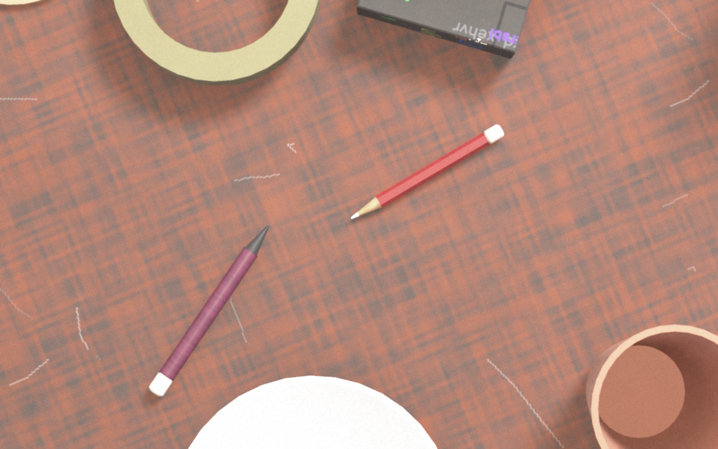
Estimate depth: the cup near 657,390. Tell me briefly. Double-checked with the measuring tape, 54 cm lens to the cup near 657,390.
The camera is separated from the cup near 657,390 by 54 cm.
